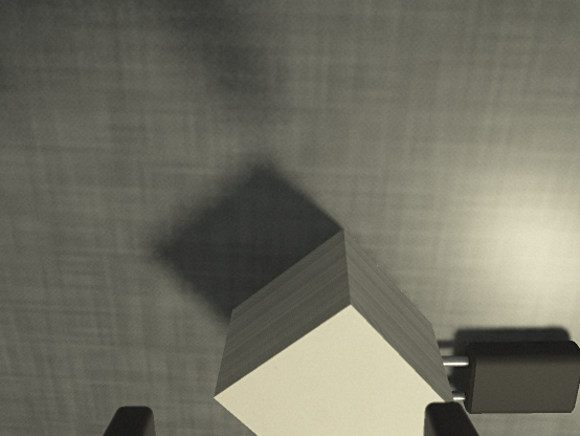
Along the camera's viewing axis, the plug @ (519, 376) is 243 mm out.
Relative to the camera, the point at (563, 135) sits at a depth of 213 mm.
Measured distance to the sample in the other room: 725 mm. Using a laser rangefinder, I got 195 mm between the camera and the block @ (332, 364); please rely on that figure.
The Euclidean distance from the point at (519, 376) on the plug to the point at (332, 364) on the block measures 95 mm.
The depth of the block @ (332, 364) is 195 mm.
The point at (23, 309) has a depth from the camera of 255 mm.
